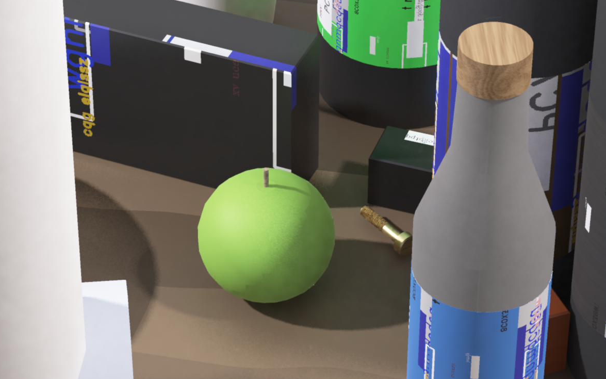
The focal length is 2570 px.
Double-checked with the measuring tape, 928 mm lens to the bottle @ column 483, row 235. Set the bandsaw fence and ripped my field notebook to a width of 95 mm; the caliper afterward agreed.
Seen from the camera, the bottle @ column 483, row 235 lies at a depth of 928 mm.
